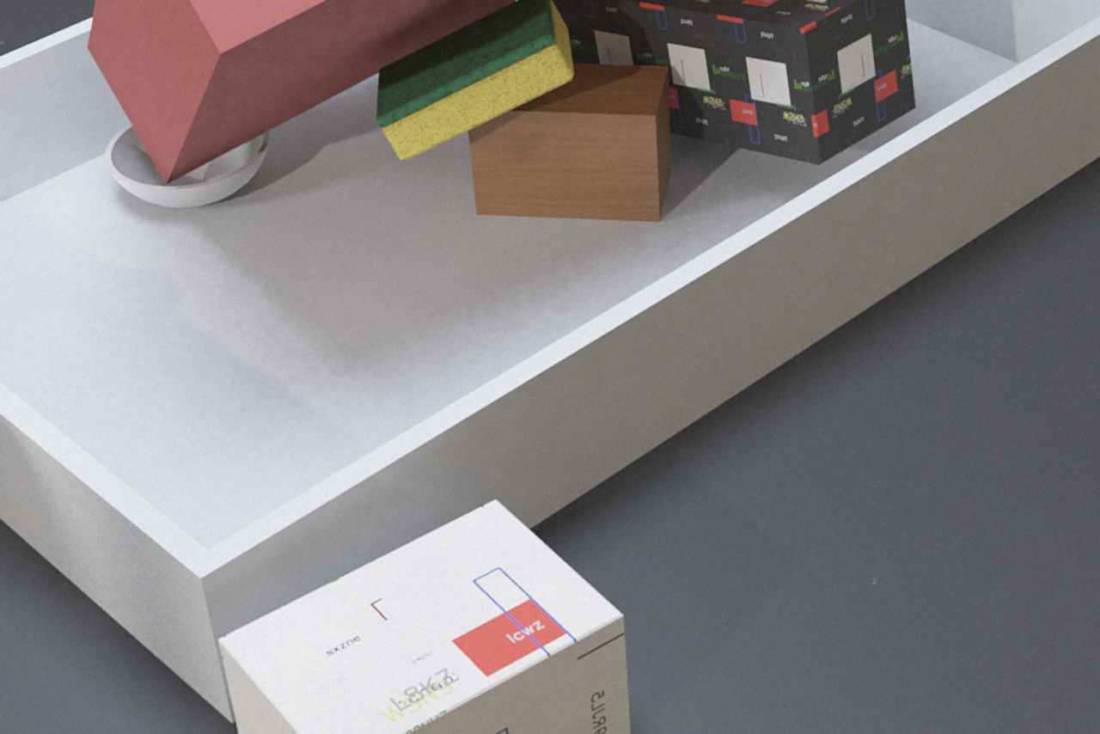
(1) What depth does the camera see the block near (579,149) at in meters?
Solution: approx. 1.04m
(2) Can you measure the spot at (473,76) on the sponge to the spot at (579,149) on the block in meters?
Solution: approx. 0.07m
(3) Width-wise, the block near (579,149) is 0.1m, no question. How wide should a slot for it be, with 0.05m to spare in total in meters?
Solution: 0.15m
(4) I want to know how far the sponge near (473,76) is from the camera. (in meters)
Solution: approx. 1.01m
